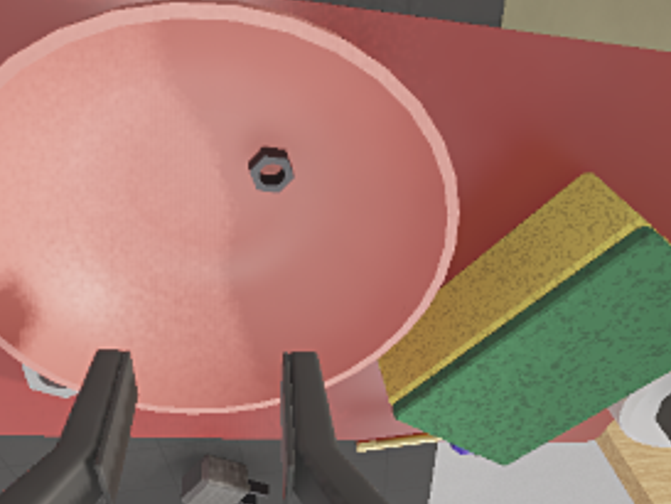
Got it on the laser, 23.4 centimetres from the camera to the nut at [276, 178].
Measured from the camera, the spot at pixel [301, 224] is 25.8 centimetres away.
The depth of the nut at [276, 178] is 23.4 centimetres.
